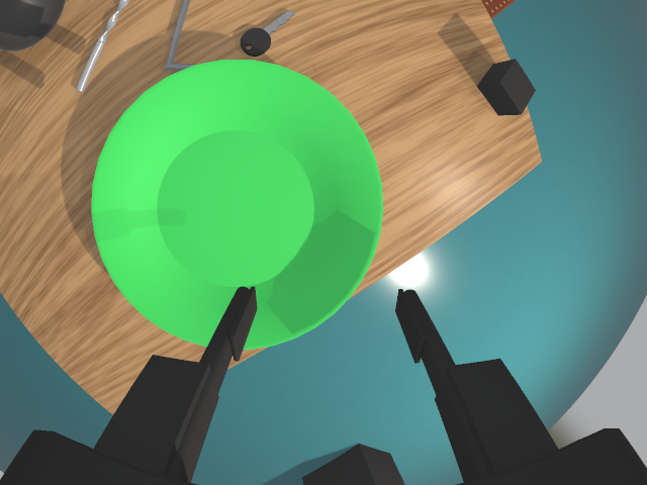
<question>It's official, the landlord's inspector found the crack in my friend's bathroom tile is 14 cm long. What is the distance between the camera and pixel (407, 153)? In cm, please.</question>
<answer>19.3 cm</answer>
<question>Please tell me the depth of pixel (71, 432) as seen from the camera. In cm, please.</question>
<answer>92.5 cm</answer>
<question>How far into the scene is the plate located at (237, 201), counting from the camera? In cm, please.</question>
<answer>17.5 cm</answer>
